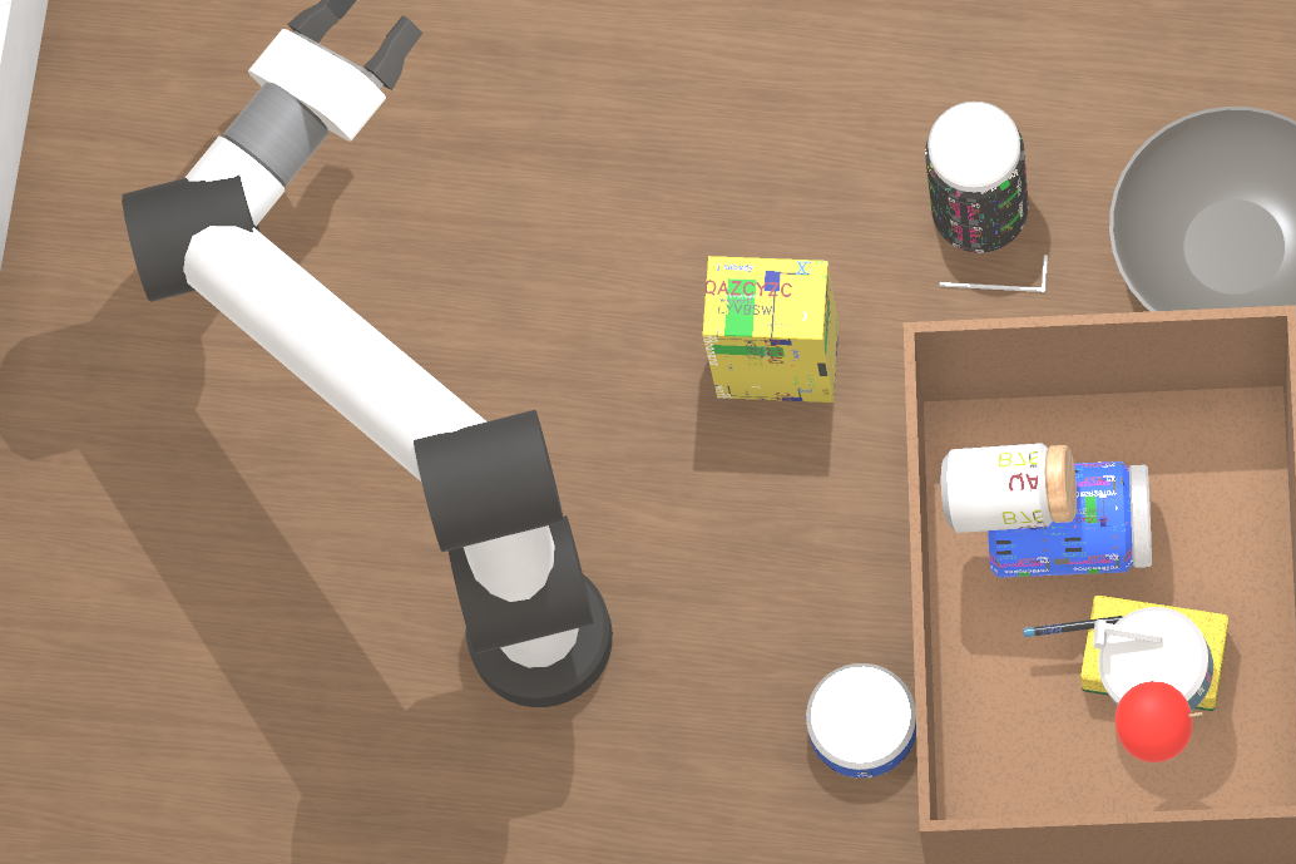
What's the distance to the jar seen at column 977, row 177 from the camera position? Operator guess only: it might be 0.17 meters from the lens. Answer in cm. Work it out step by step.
Physical size: about 7.5 cm
Endpoints: (929, 182), (1025, 171)
Size in the image = sqrt((1025 - 929)^2 + (182 - 171)^2) = 97 px
Focal length: about 5800 px
Distance = focal length * physical size / size in the image = 5800 * 7.5 / 97 = 448.5 cm
